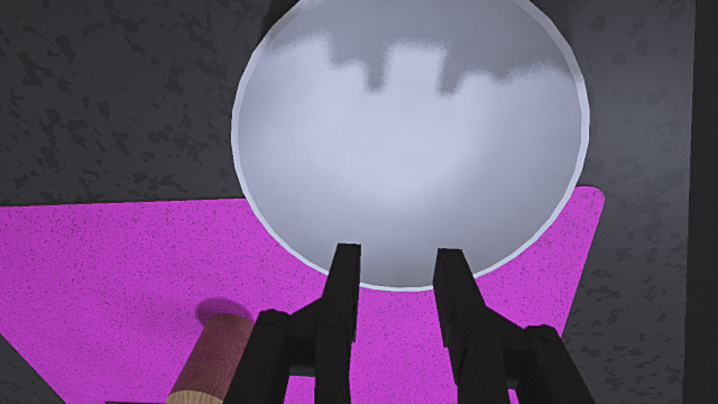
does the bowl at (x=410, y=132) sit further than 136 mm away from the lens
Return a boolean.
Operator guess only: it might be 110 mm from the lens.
True

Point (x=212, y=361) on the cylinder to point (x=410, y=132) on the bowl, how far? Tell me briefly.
About 213 mm apart.

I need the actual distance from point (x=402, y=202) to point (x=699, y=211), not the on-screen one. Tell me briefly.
Approximately 1195 mm.

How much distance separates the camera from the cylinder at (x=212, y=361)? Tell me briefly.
Roughly 261 mm from the viewpoint.

